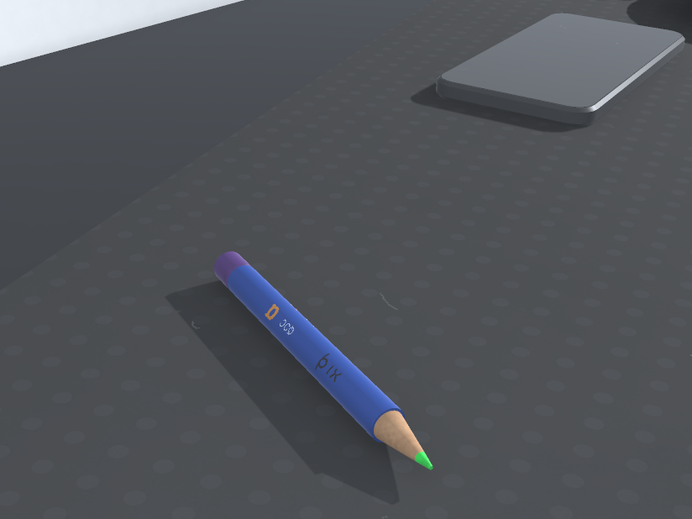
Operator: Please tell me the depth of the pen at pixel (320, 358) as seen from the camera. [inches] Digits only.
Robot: 10.6
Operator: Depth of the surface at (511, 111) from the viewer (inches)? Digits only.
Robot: 18.1
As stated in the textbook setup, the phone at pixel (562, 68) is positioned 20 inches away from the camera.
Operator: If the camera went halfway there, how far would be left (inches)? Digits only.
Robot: 10
